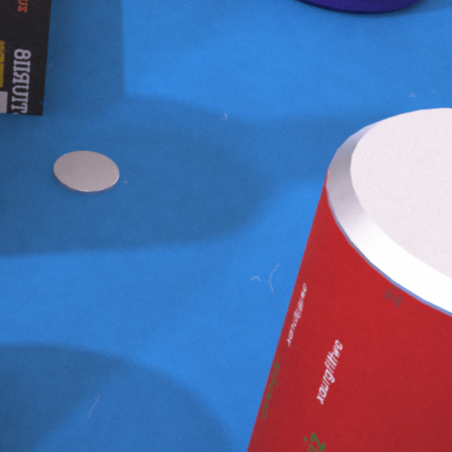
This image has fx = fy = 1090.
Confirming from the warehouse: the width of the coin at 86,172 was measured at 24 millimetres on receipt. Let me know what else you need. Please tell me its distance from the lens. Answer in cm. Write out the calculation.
Actual size = 2.4 cm (given)
Edge pixels: (53, 172), (119, 172)
Size in pixels = 119 - 53 = 66 px
Depth = focal length * actual size / size in pixels = 1090 * 2.4 / 66 = 39.6 cm
